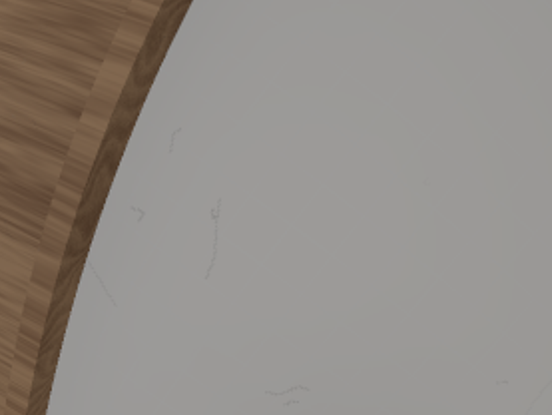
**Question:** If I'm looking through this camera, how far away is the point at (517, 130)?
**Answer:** 7.9cm

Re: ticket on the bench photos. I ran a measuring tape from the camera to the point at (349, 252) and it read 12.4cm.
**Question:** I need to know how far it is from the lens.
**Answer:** 12.4cm

